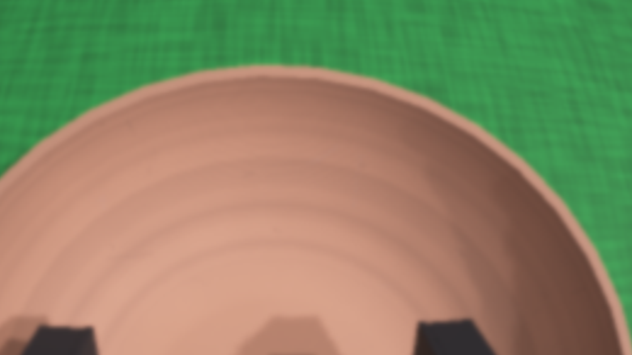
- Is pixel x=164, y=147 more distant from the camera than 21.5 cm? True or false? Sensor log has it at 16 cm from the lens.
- false
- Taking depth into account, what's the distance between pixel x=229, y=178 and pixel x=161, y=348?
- about 5.9 cm
